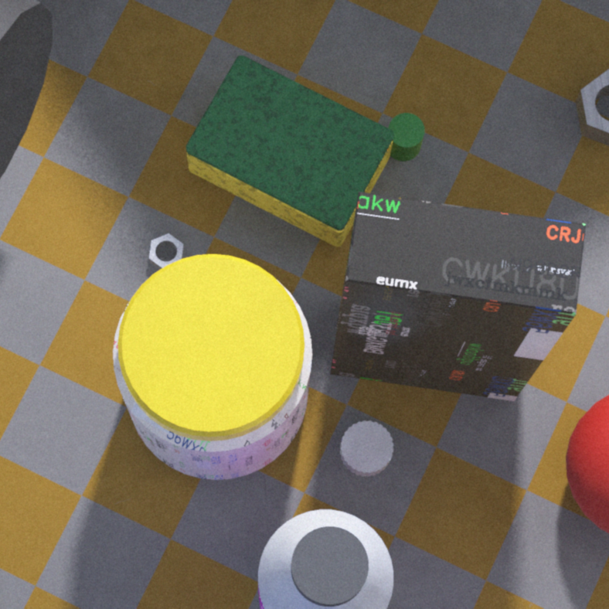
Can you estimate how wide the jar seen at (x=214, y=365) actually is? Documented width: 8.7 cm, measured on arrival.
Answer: 8.7 cm
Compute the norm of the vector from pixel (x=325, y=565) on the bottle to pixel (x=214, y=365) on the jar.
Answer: 11.9 cm
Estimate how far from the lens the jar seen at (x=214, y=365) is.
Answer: 76.8 cm
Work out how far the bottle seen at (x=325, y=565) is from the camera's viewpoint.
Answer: 68.8 cm
